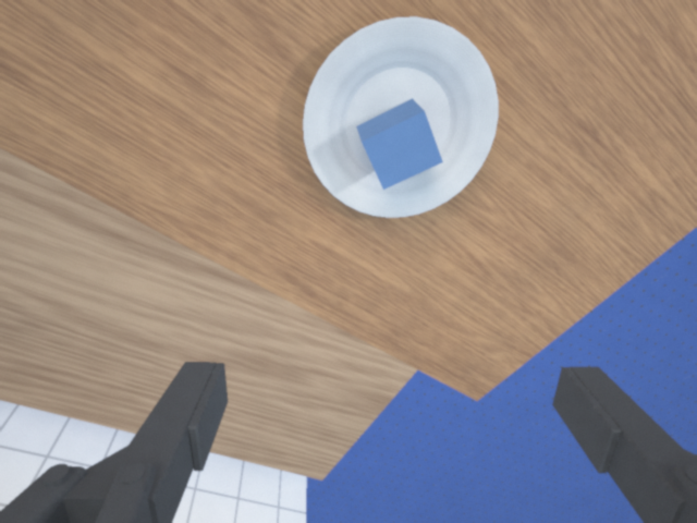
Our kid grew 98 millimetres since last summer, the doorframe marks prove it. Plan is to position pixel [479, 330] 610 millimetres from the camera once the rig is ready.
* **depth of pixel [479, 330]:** 443 millimetres
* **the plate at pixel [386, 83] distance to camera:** 305 millimetres
